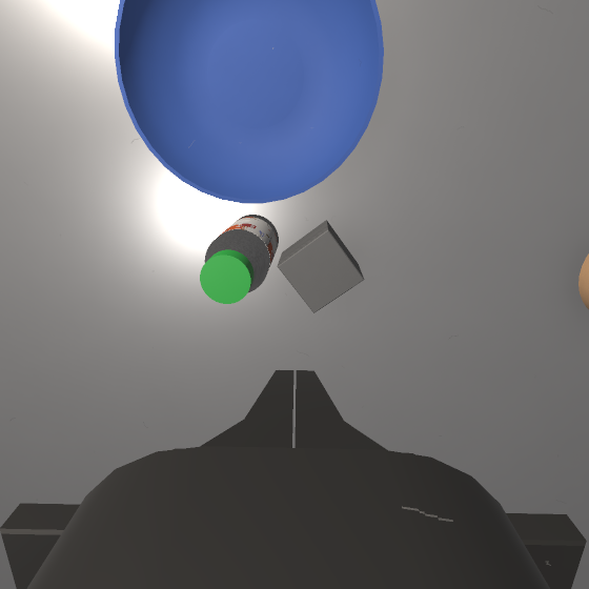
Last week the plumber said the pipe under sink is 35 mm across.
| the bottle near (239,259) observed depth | 230 mm |
